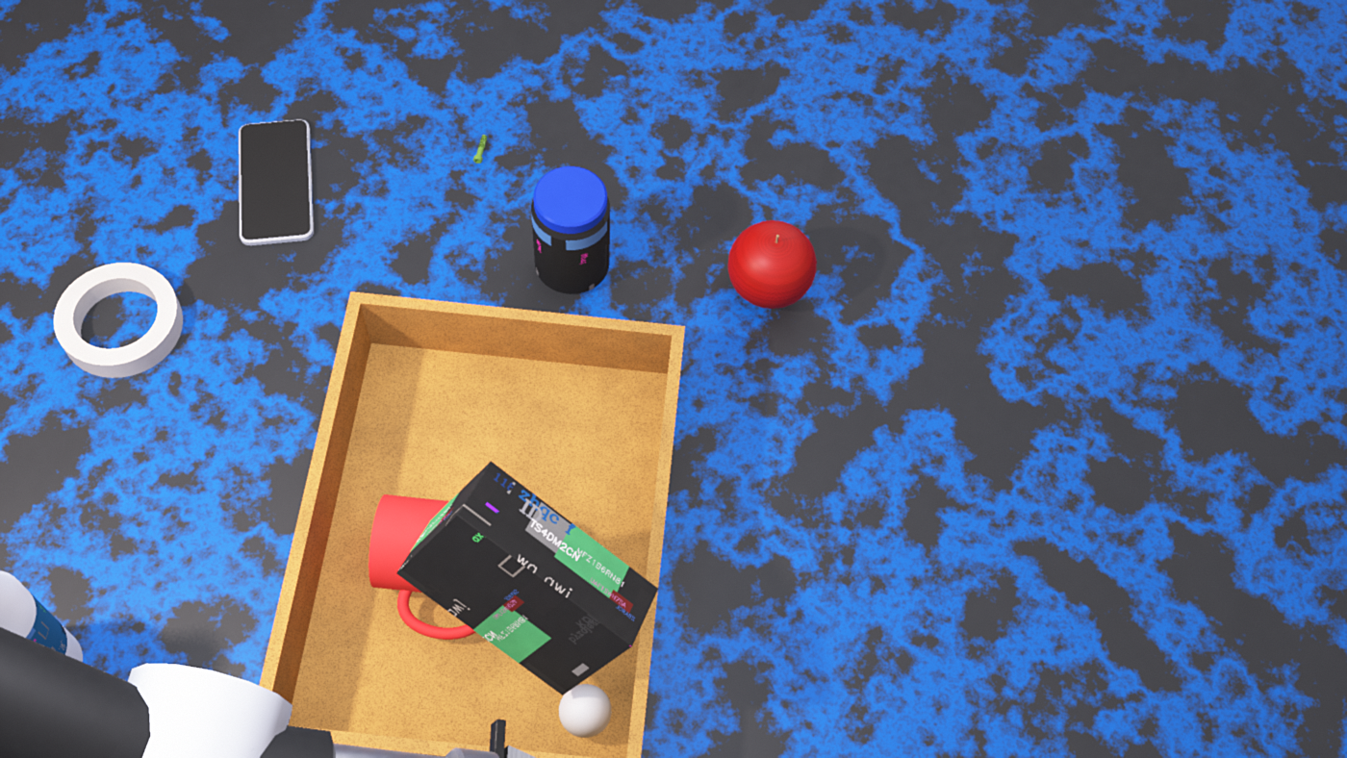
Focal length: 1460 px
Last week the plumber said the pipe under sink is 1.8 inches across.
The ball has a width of 1.6 inches.
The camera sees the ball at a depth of 46 inches.
